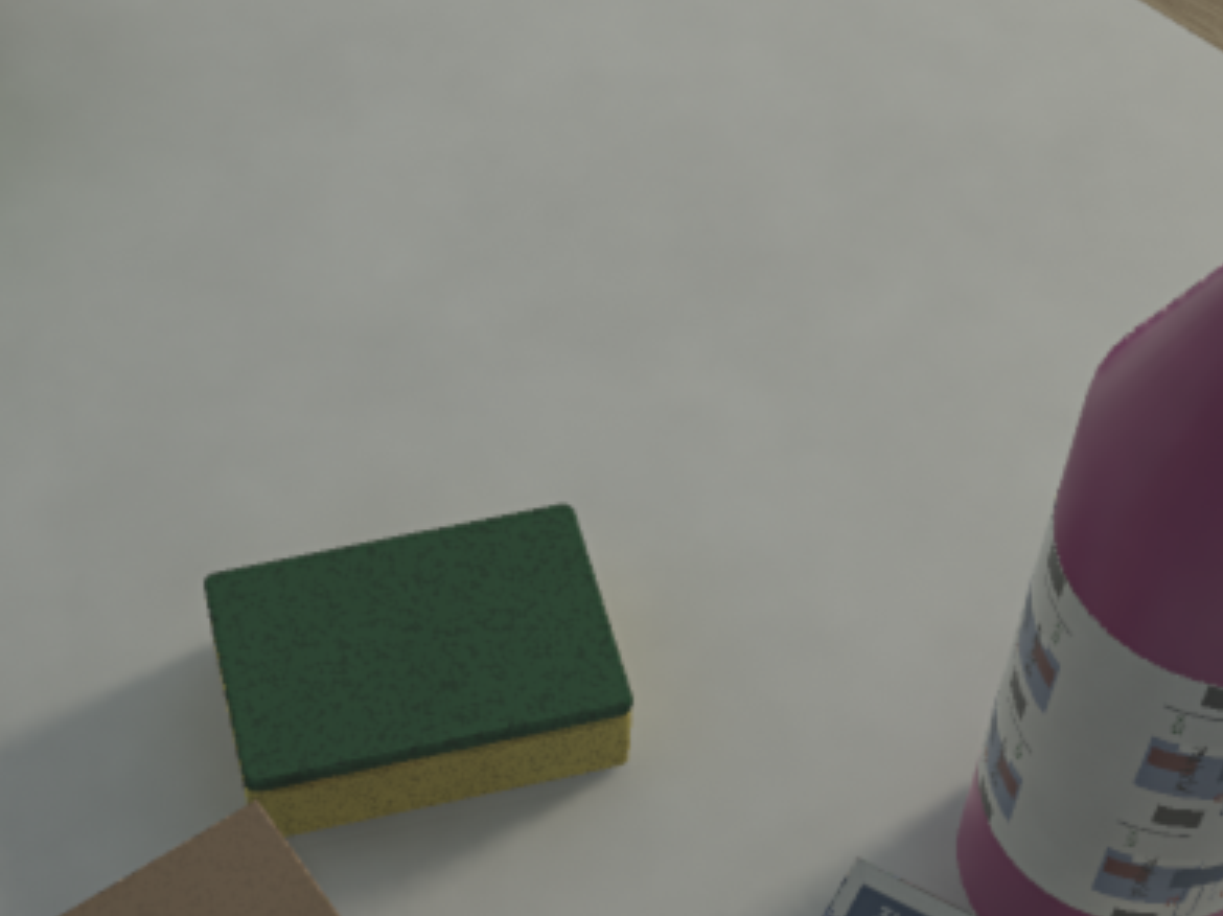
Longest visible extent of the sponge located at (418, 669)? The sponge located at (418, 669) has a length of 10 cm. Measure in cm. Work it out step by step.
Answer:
True span = 10.0 cm (your figure)
So the length is 10.0 cm.
